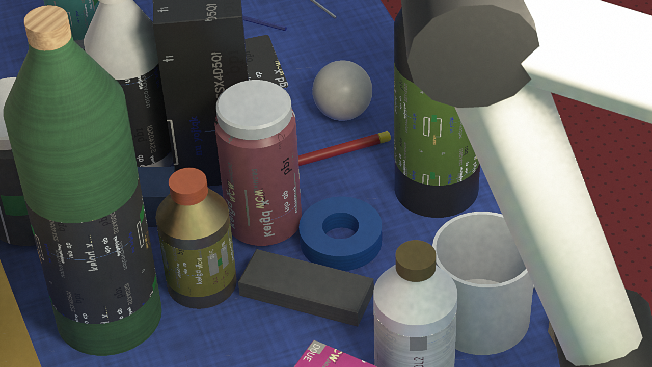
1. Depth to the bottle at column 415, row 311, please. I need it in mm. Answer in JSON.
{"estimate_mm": 1052}
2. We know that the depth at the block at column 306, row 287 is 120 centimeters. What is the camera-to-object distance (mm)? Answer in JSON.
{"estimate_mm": 1200}
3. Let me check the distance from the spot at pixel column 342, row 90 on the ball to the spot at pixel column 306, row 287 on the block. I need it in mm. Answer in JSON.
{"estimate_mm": 225}
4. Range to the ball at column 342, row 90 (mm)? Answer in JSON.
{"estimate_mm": 1339}
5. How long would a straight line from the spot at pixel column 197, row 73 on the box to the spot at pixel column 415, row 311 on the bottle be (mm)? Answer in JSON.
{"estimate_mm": 304}
